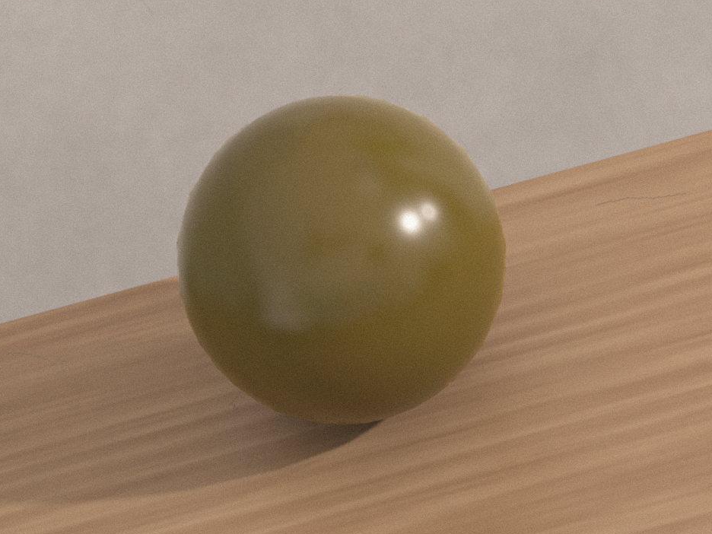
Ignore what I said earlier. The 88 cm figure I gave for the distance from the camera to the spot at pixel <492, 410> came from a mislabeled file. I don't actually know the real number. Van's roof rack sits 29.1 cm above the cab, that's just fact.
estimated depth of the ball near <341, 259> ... 62.4 cm
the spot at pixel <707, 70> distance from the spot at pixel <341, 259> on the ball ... 40.8 cm
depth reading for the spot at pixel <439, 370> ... 64 cm
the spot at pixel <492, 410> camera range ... 65.7 cm
